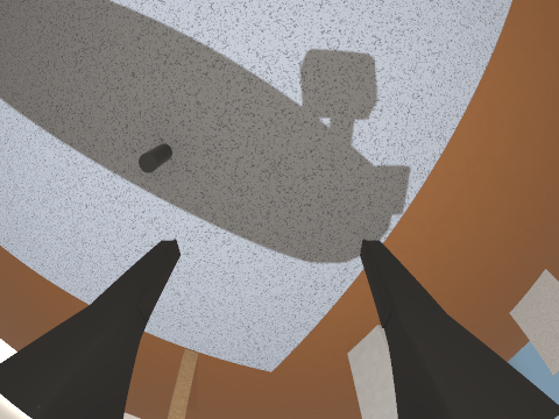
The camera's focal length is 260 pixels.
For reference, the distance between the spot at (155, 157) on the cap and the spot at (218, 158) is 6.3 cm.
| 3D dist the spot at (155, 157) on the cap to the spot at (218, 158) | 6.3 cm. |
